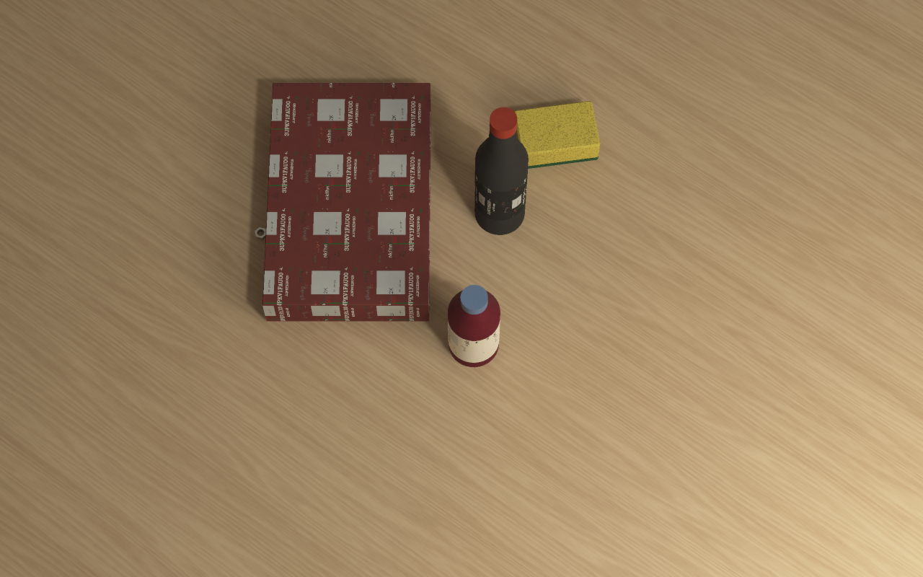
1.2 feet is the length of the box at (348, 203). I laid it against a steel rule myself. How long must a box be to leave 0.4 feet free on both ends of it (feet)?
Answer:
2 feet
